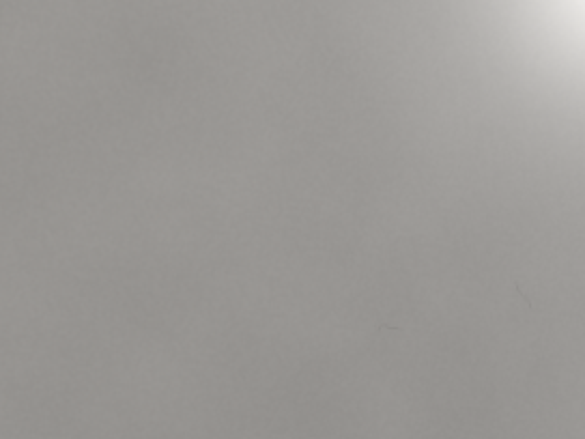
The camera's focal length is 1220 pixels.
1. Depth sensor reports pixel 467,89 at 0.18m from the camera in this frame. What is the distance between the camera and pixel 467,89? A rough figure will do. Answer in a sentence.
The camera is 0.18m from pixel 467,89.
